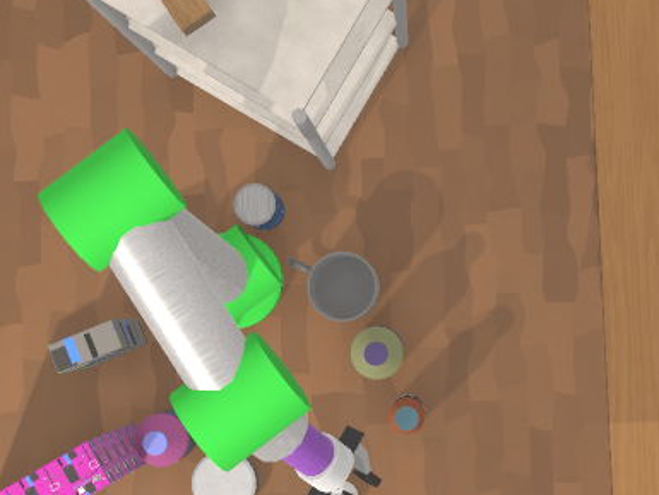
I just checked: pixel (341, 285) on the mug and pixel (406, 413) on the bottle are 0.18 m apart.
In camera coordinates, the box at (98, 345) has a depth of 1.46 m.
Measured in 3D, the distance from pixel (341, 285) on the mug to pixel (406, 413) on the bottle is 0.18 m.
